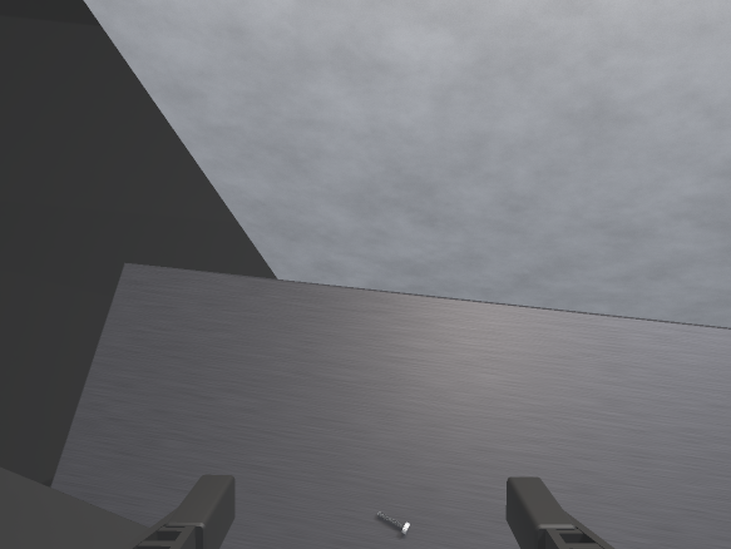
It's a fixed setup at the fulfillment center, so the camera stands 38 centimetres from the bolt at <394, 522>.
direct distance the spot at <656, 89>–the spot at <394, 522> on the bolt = 35 centimetres
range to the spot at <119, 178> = 155 centimetres
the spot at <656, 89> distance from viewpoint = 41 centimetres
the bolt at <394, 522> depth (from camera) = 38 centimetres
